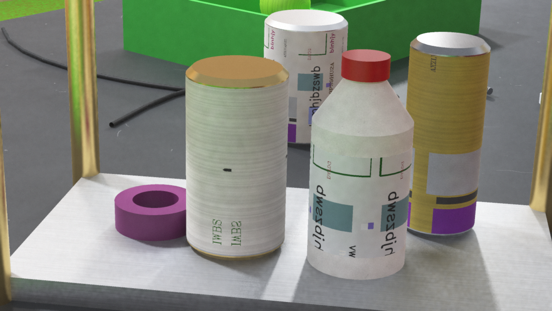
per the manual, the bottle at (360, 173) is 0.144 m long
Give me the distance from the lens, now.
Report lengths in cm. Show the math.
Real size ≈ 14.4 cm (from the question)
Edges: (352, 279), (367, 49)
Apparent size = √((367 − 352)² + (279 − 49)²) = 230 px
Focal length ≈ 1070 px
Depth = focal length × real size ÷ apparent size = 1070 × 14.4 ÷ 230 = 67.0 cm
